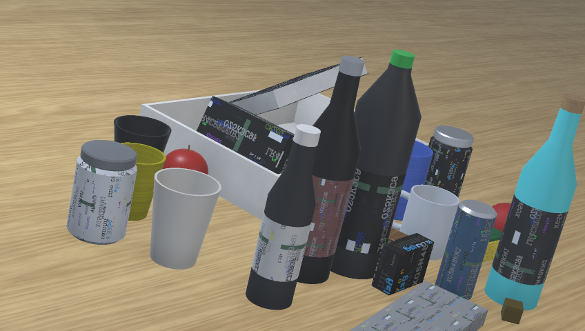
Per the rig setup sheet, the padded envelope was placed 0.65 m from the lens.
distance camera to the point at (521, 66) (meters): 2.9
